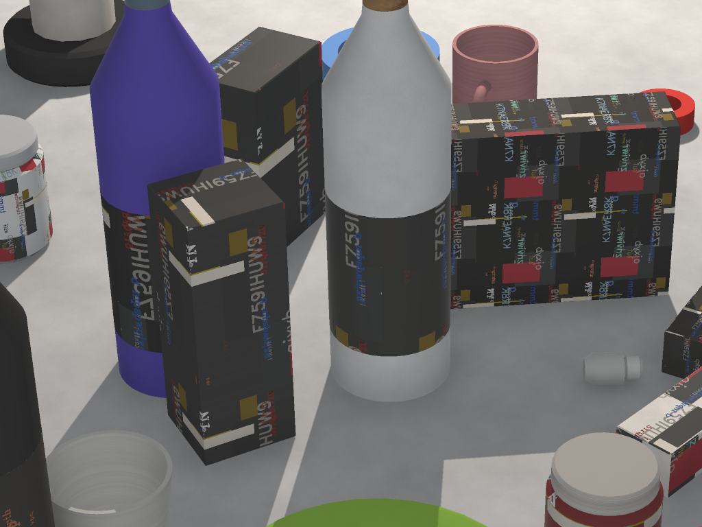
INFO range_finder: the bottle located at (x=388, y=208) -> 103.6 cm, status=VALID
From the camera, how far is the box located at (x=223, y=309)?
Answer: 101.4 cm
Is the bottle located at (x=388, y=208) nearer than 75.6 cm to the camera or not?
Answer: no
